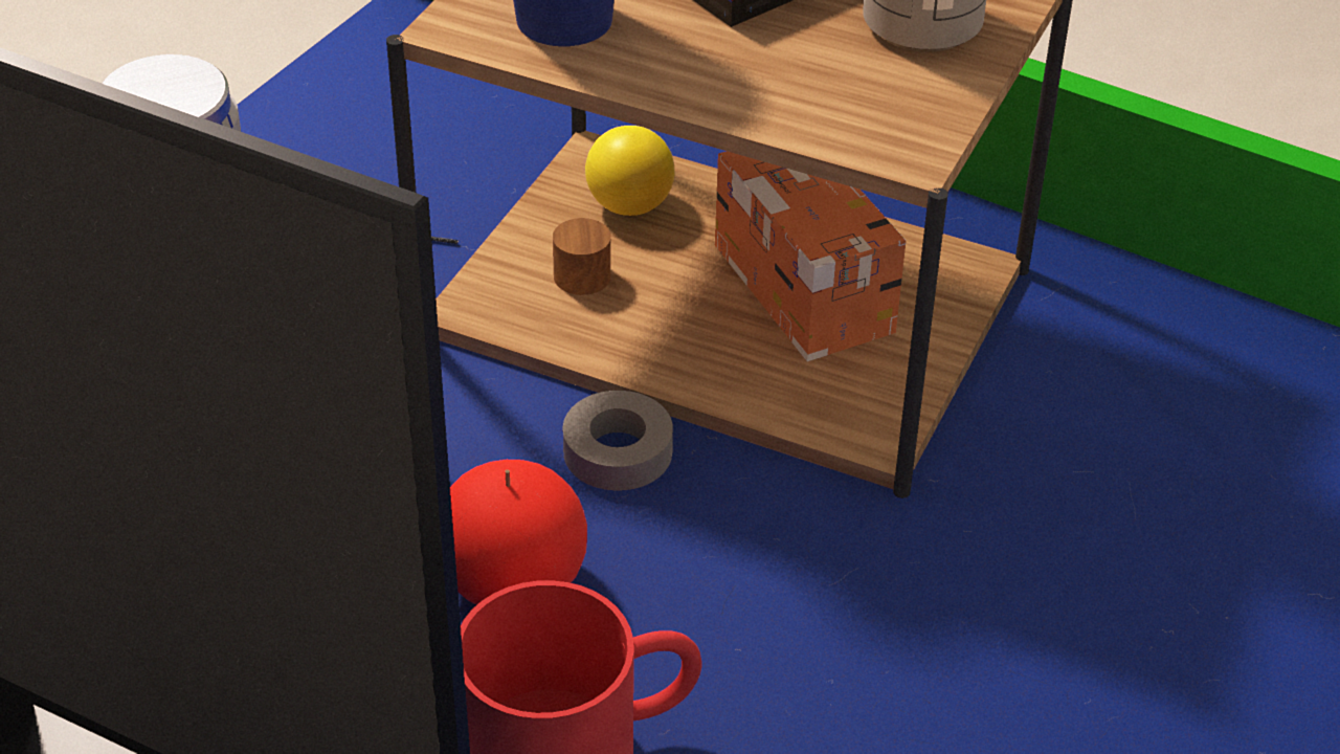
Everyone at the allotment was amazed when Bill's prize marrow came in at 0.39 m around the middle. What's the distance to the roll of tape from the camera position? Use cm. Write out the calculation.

Real size ≈ 6.1 cm
Edges: (563, 440), (672, 440)
Size in pixels = 672 - 563 = 109 px
Focal length ≈ 2190 px
Distance = focal length * real size / size in pixels = 2190 * 6.1 / 109 = 122.6 cm
